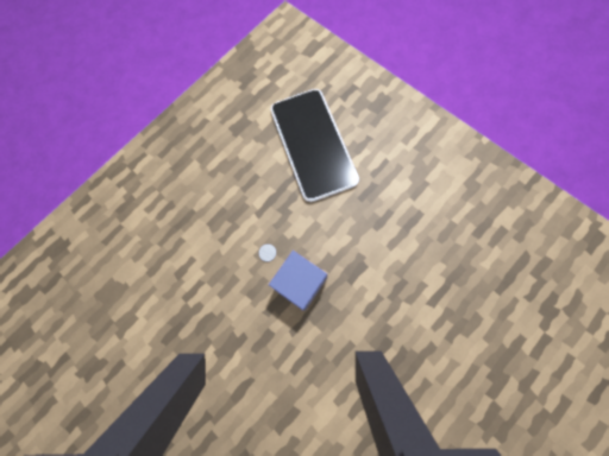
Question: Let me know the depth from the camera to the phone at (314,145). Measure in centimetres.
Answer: About 41.2 cm from the camera.

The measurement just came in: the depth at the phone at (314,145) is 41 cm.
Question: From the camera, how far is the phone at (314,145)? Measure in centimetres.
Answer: The answer is 41 cm.

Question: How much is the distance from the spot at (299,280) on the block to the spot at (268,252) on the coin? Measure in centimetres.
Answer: It comes to 7.1 cm.

